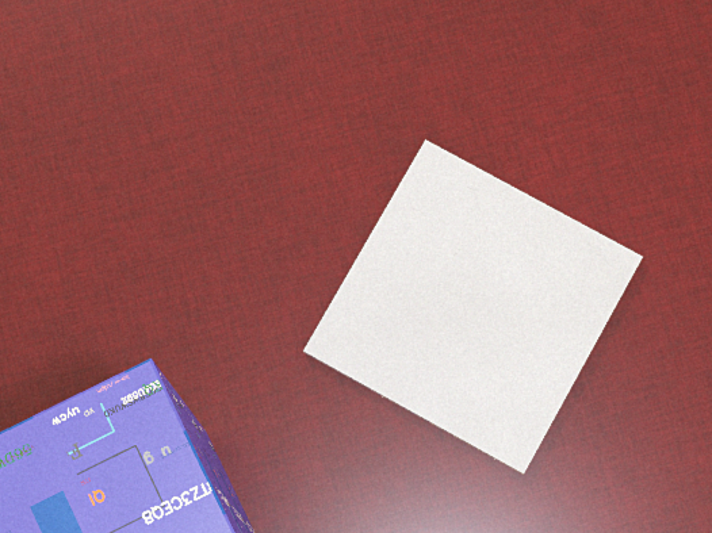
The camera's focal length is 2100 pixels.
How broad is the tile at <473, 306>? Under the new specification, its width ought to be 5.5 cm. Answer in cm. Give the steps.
Depth ≈ 78.7 cm
Opposite edges: (365, 245), (583, 366)
Size in the image = √((583 - 365)² + (366 - 245)²) = 249 px
Actual size = depth × size in the image / focal length = 78.7 × 249 / 2100 = 9.3 cm
